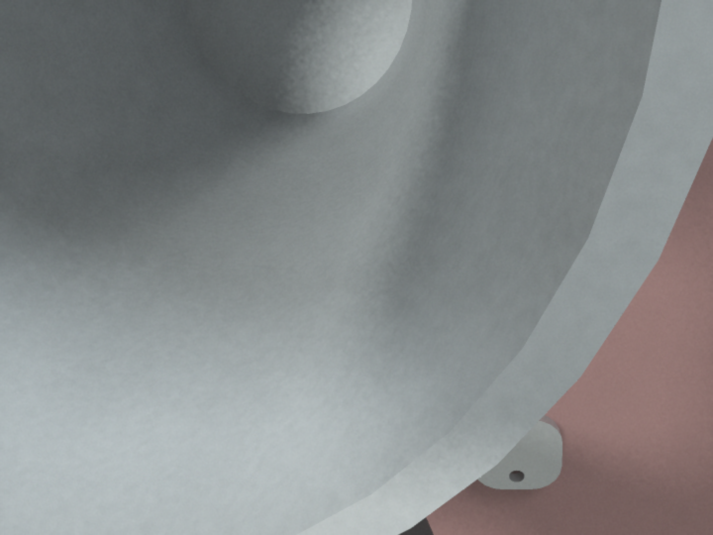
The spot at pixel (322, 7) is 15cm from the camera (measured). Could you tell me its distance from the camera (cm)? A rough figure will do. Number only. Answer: 15
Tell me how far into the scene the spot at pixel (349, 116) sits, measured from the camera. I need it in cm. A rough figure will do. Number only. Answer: 15
